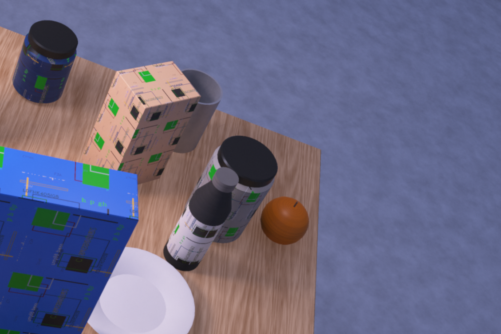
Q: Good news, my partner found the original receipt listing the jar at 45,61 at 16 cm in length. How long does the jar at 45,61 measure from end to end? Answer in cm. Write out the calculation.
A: Actual size = 16.0 cm, as given
Answer: 16.0 cm
